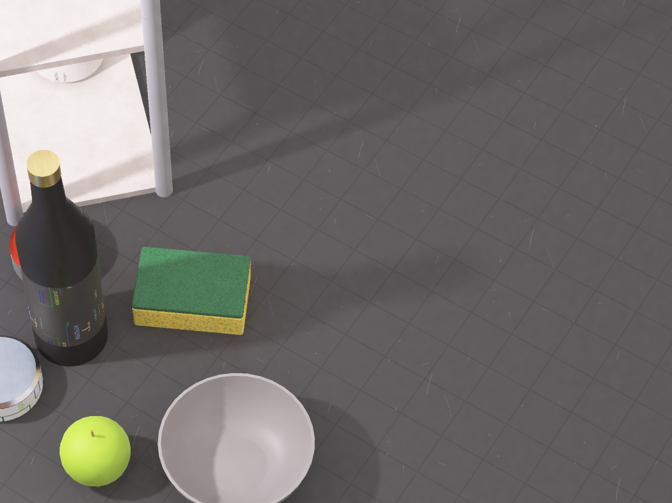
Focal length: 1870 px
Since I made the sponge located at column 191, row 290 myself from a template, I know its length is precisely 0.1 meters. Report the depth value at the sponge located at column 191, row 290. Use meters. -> 1.6 meters.
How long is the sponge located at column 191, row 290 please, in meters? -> 0.1 meters.
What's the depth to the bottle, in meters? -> 1.5 meters.
